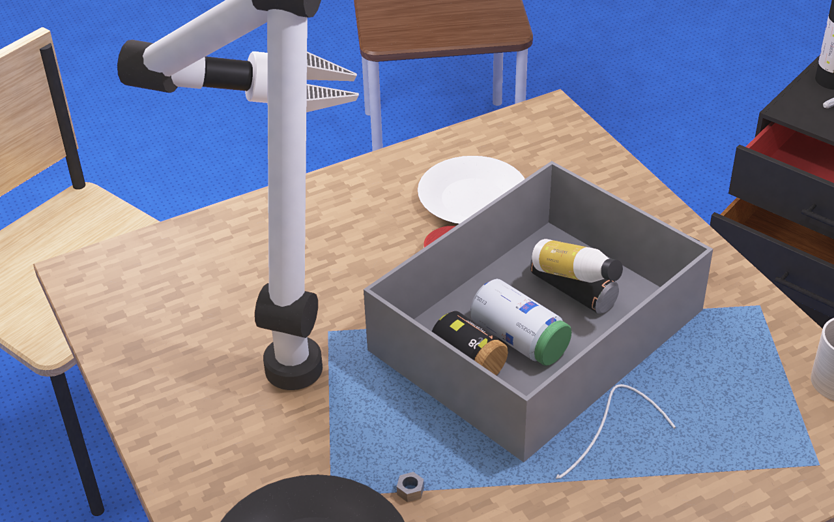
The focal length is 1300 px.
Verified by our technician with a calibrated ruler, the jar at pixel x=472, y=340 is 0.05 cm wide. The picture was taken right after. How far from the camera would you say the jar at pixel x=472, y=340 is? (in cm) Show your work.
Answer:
0.05 cm can't be right, so I'll go by the picture.
Physical size ≈ 4.6 cm
Endpoints: (463, 353), (481, 327)
Apparent size = √((481 − 463)² + (353 − 327)²) = 32 px
Distance = focal length × physical size ÷ apparent size = 1300 × 4.6 ÷ 32 = 186.9 cm
